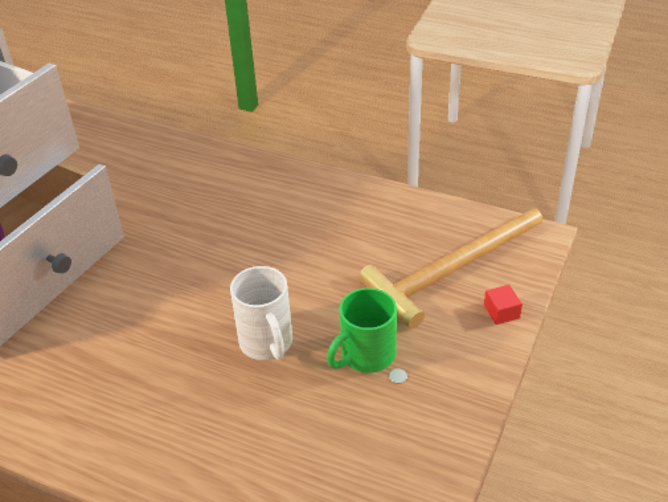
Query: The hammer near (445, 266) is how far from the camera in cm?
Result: 121 cm
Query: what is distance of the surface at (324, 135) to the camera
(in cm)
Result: 252 cm
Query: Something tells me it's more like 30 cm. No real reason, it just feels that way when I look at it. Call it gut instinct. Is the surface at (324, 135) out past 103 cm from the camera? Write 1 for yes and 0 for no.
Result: 1
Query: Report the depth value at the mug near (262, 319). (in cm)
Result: 108 cm
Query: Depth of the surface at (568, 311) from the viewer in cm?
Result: 199 cm
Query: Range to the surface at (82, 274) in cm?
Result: 126 cm
